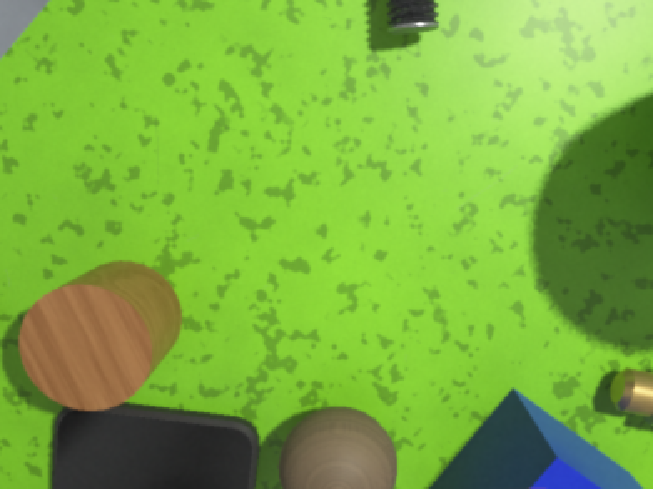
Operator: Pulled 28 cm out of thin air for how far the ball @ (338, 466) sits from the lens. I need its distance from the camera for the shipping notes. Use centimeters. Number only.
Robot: 22
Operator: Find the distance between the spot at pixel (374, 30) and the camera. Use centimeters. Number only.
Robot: 23
